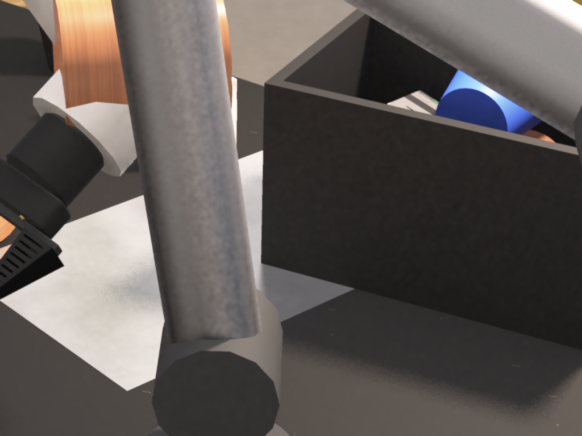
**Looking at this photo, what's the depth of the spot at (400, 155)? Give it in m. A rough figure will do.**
Approximately 1.5 m

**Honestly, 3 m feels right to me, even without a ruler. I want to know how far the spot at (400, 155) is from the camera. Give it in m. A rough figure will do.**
Approximately 1.5 m

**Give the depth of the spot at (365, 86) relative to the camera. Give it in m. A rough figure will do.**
Approximately 1.7 m

